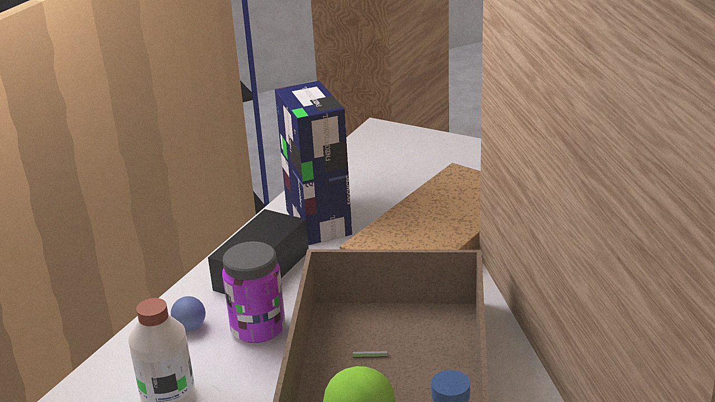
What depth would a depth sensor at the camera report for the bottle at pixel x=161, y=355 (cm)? 98.6 cm
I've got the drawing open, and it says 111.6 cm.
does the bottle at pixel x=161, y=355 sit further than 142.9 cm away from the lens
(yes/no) no
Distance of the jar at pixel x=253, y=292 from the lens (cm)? 122.1 cm
